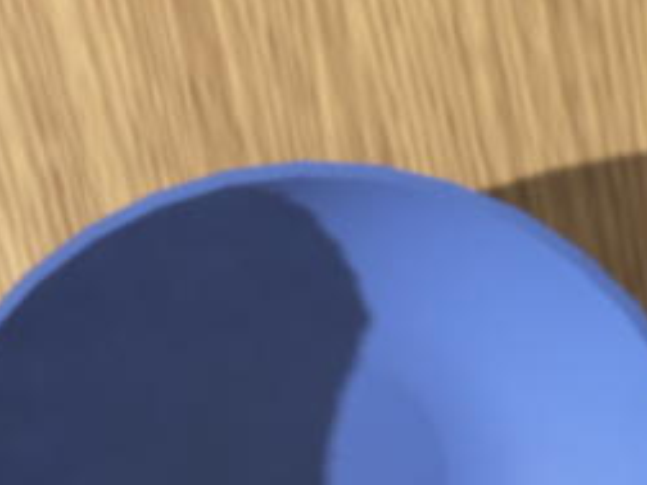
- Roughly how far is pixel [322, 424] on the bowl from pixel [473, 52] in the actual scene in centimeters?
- 10.2 centimeters
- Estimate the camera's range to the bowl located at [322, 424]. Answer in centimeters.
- 19.9 centimeters
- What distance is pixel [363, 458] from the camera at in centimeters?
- 20.1 centimeters
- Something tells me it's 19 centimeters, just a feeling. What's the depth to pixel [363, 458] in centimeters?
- 20.1 centimeters
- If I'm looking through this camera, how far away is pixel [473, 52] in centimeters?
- 19.1 centimeters
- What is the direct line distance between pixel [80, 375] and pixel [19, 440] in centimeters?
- 1.9 centimeters
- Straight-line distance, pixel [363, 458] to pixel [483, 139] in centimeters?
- 8.7 centimeters
